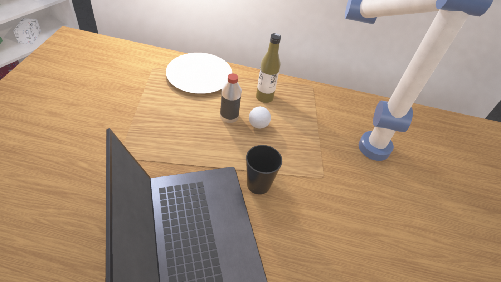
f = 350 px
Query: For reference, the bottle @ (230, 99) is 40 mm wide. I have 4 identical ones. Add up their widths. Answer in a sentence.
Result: That comes to 160 mm.
